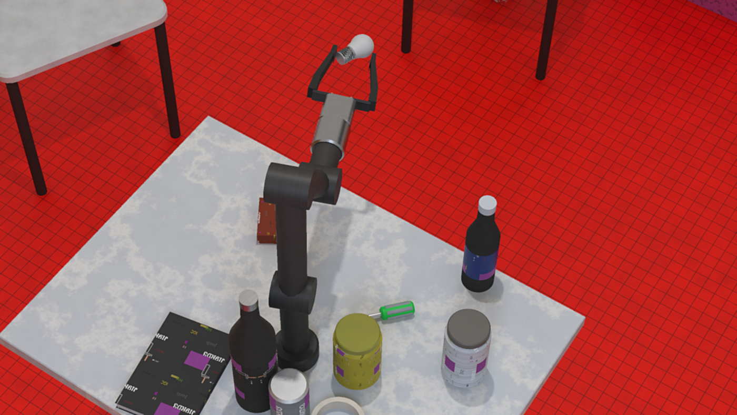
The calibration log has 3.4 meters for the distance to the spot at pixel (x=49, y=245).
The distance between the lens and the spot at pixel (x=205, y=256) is 2.5 meters.
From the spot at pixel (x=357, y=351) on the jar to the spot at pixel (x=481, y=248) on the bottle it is 0.3 meters.
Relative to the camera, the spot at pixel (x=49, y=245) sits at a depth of 3.4 meters.
